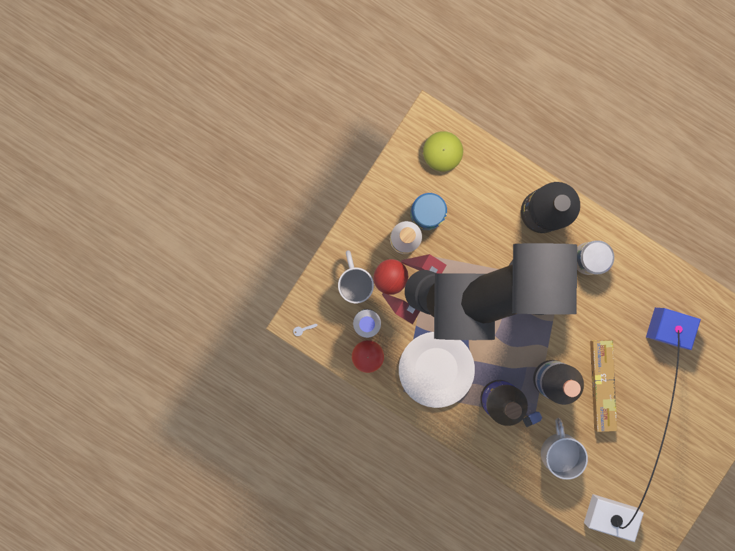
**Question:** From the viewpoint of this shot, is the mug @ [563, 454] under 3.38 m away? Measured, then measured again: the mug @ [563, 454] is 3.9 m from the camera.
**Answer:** No.

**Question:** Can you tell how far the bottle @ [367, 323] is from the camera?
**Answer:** 3.69 m from the camera.

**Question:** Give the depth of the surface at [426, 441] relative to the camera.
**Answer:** 4.72 m.

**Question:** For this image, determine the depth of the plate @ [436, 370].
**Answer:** The depth is 3.9 m.

